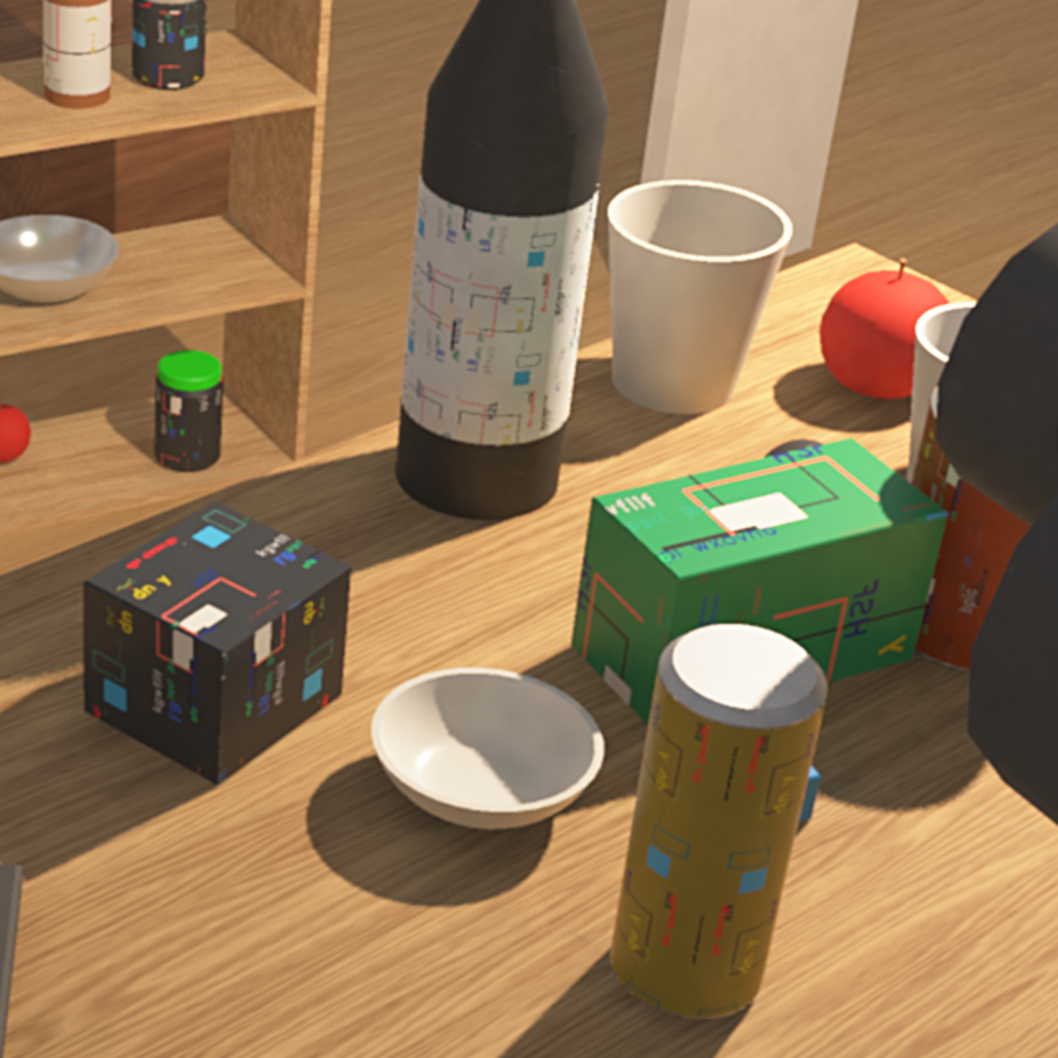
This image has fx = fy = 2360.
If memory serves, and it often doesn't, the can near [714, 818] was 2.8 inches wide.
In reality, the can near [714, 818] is 2 inches wide.
